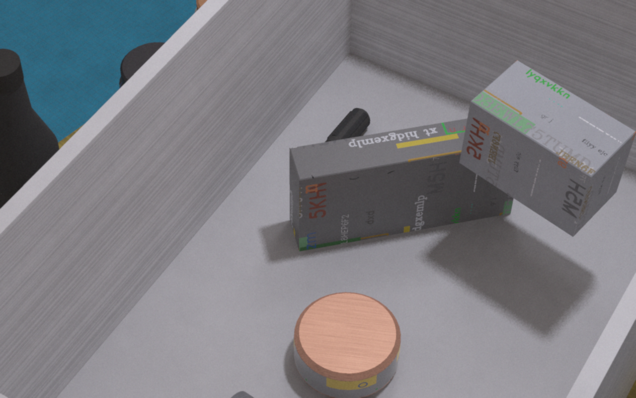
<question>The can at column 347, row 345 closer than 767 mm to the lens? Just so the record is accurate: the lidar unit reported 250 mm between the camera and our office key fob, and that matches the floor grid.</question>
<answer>No</answer>
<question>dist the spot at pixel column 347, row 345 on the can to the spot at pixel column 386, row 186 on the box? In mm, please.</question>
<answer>146</answer>
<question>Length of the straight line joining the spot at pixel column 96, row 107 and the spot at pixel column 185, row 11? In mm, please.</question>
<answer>317</answer>
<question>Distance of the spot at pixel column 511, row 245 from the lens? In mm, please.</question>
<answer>1152</answer>
